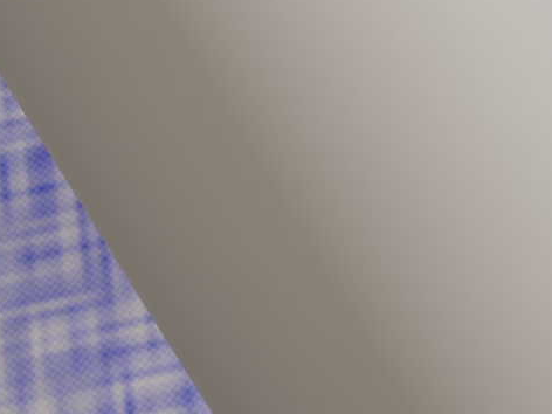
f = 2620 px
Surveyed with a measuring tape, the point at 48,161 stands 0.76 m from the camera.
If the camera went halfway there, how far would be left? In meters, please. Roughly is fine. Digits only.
0.38

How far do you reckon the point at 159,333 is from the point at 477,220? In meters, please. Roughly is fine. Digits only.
0.5

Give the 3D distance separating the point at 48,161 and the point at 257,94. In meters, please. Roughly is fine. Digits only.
0.53

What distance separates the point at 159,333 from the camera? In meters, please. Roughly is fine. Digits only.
0.72

